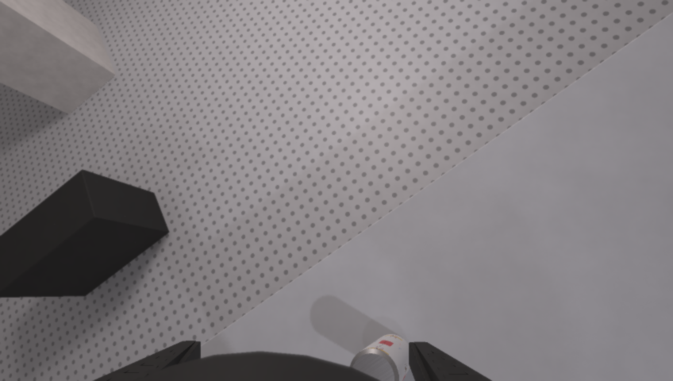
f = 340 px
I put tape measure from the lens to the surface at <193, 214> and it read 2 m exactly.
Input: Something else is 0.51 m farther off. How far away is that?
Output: It works out to 2.51 m.
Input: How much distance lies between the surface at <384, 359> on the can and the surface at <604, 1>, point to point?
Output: Straight line: 1.986 m.
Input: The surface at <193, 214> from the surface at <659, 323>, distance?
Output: It comes to 1.998 m.
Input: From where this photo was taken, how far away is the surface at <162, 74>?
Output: That's 2.417 m.
